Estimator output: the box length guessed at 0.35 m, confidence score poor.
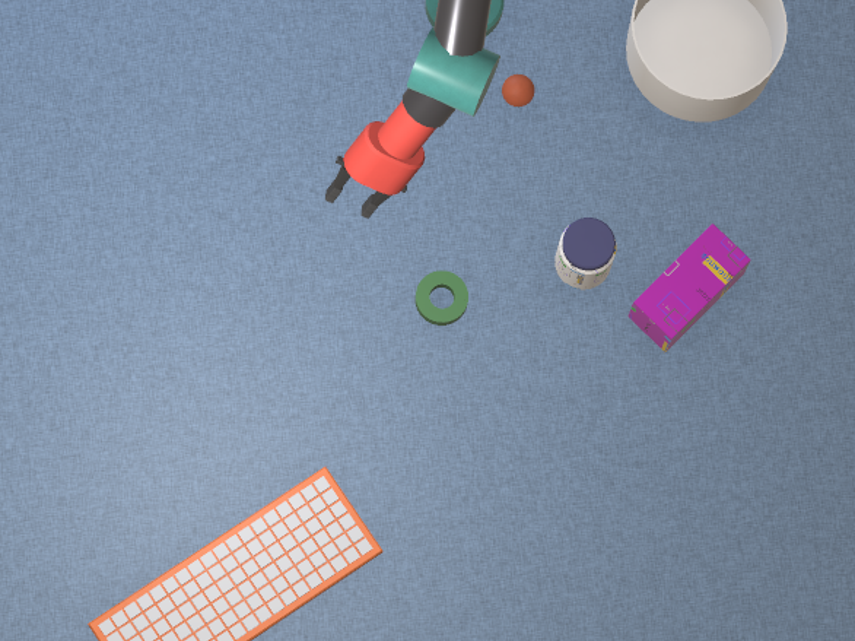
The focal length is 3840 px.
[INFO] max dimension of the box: 0.16 m.
